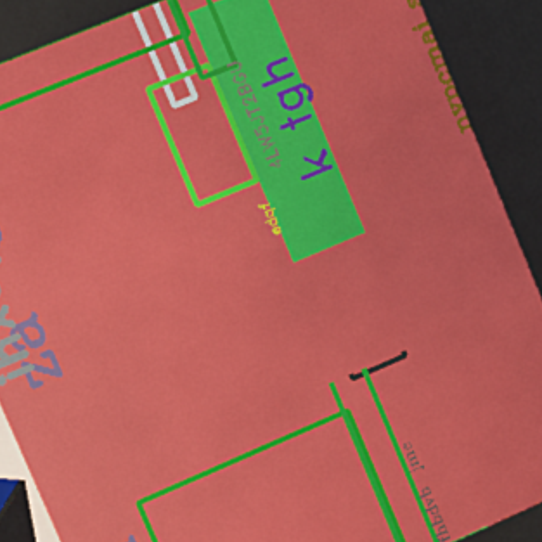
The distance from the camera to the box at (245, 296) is 21.2 centimetres.
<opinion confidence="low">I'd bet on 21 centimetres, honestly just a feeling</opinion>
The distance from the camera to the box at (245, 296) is 21.2 centimetres.
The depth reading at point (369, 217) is 21.4 centimetres.
